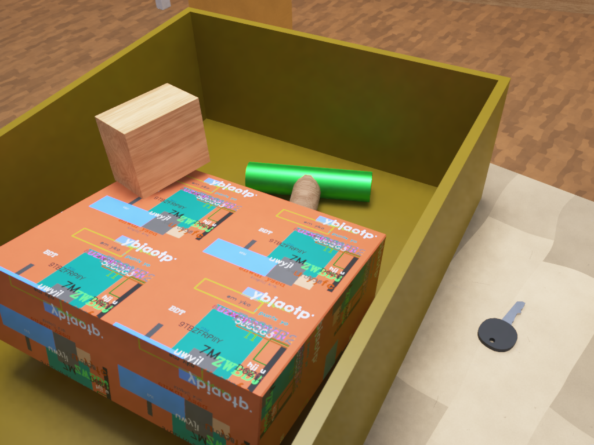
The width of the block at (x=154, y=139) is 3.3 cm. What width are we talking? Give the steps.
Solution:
True size = 3.3 cm (from the question)
There's nothing to calculate: the width is 3.3 cm.
